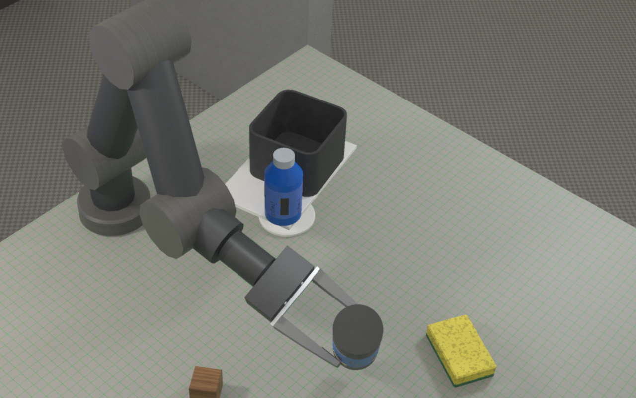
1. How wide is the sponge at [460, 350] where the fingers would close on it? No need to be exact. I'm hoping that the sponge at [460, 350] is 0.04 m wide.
around 0.07 m
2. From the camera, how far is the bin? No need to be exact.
around 1.59 m
